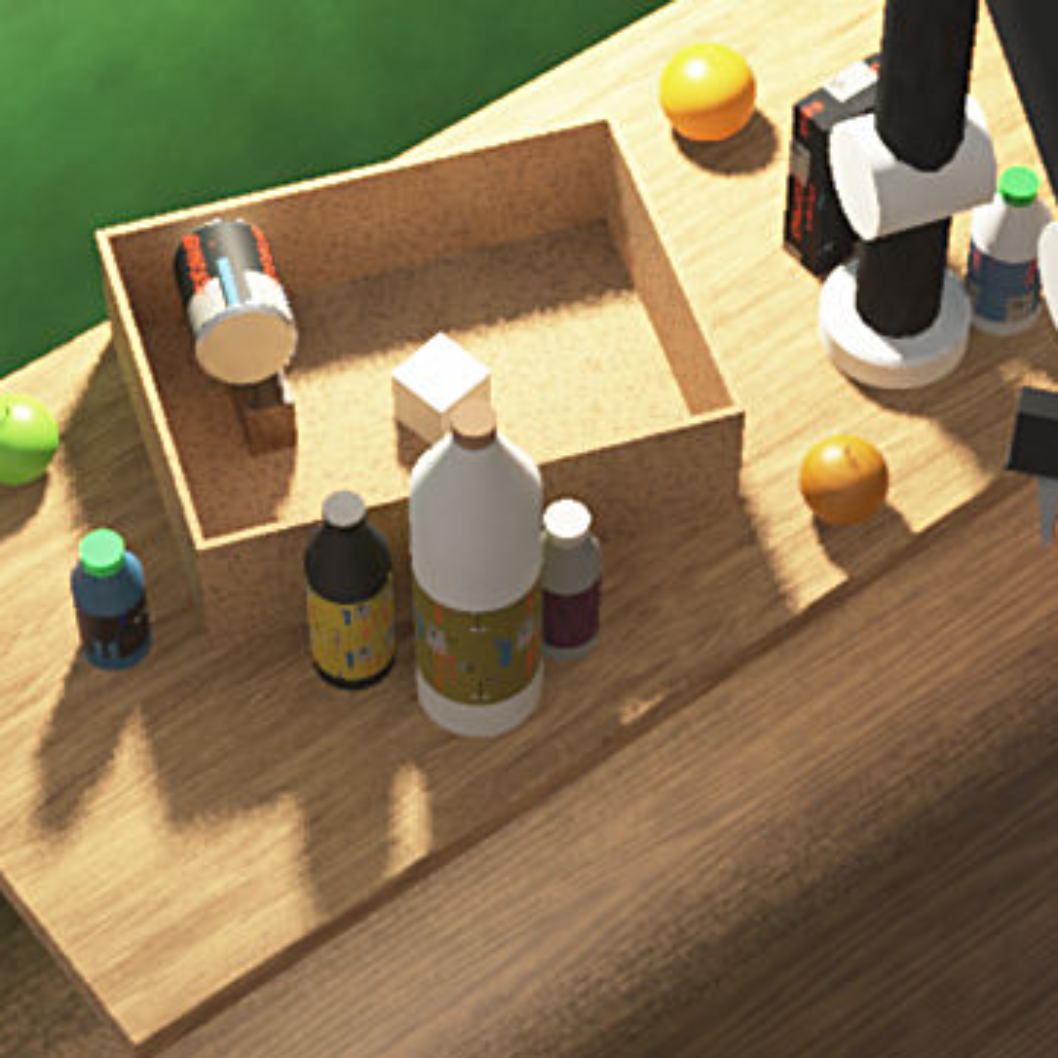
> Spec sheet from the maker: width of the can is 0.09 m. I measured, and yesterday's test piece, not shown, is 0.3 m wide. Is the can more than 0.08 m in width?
yes
